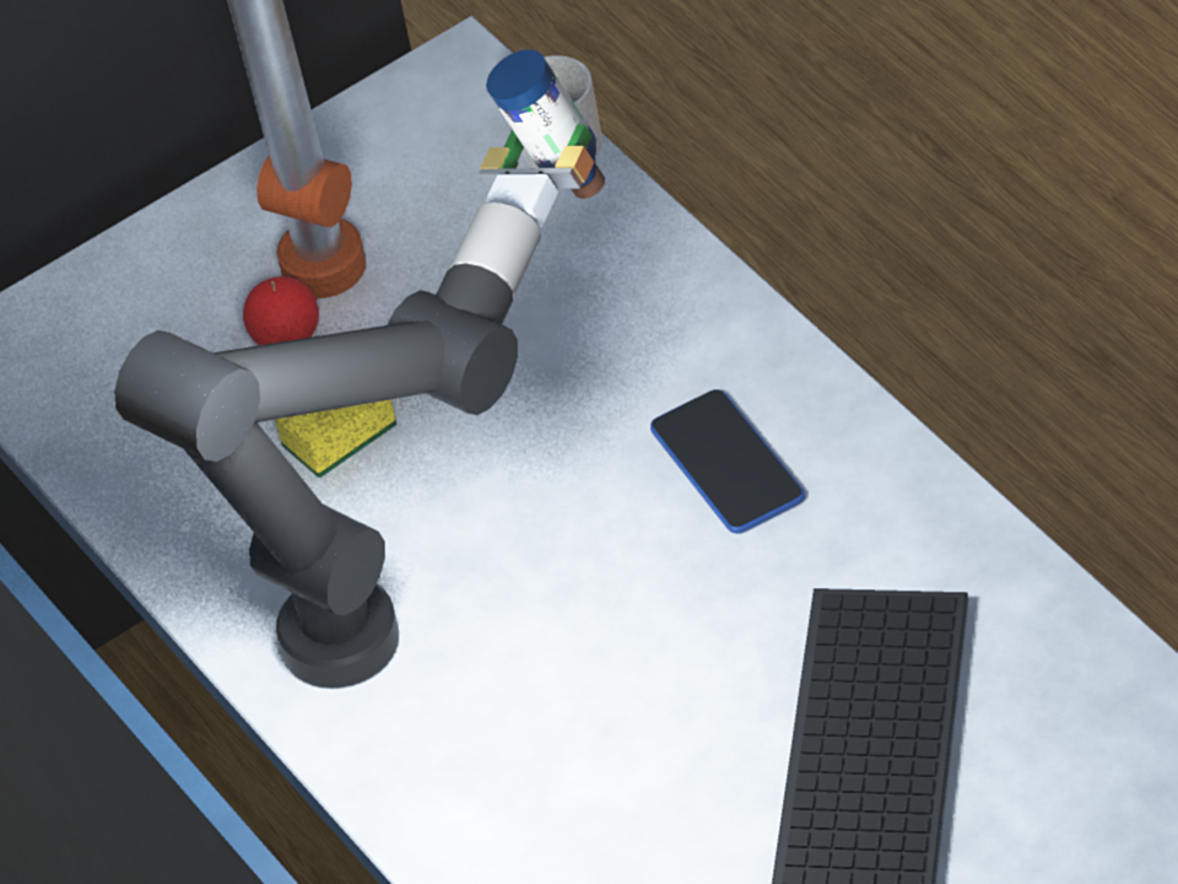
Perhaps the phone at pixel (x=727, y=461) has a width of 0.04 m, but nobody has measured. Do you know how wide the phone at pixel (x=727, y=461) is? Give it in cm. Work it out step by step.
Distance ≈ 423.6 cm
Edges: (694, 487), (758, 436)
Size in the image = √((758 − 694)² + (487 − 436)²) = 82 px
Focal length ≈ 4900 px
Real size = distance × size in the image ÷ focal length = 423.6 × 82 ÷ 4900 = 7.1 cm
